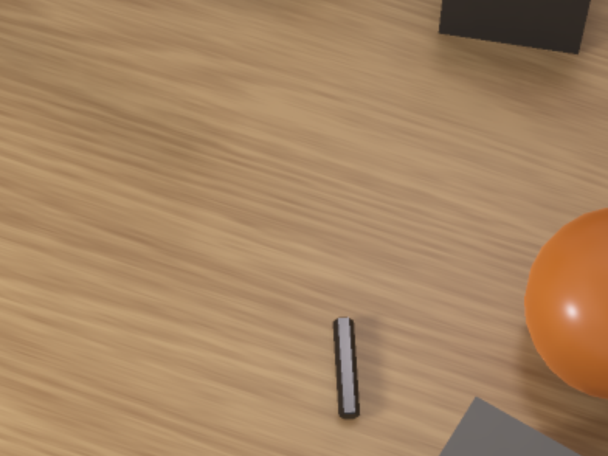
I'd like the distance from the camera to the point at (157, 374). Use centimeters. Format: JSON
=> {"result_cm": 94.6}
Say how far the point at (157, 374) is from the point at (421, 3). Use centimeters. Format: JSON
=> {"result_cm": 19.2}
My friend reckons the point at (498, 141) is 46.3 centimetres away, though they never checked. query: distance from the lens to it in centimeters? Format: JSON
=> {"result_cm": 98.8}
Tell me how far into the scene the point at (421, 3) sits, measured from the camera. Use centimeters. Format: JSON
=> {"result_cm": 101.3}
